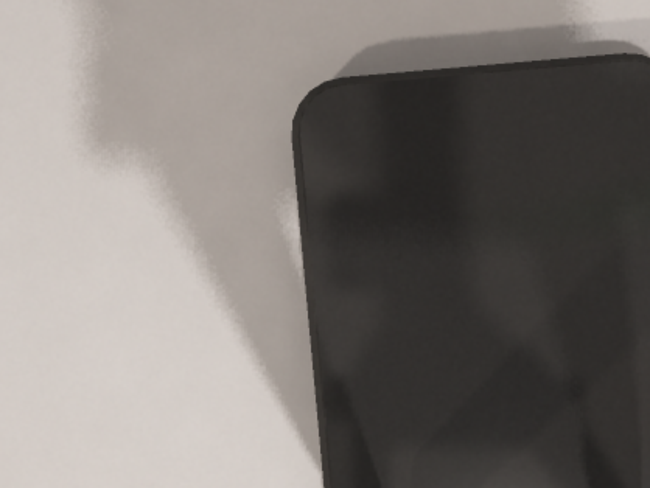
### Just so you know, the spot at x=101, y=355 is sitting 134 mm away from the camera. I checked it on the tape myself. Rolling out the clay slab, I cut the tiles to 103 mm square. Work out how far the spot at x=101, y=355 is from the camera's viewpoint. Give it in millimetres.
134

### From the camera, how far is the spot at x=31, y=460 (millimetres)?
135

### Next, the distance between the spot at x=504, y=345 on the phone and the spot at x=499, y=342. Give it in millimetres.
1

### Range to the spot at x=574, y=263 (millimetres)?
118

